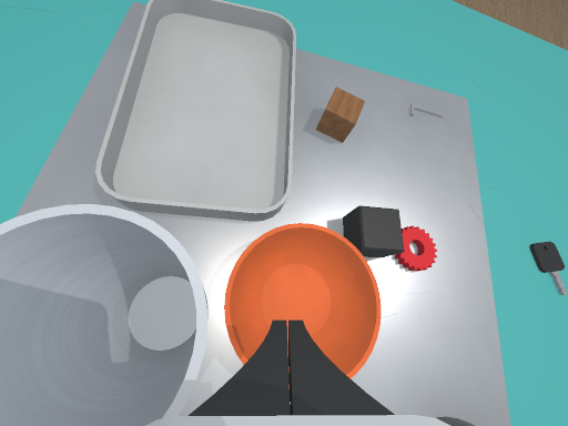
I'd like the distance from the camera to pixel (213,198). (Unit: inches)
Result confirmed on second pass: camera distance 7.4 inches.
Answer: 7.4 inches
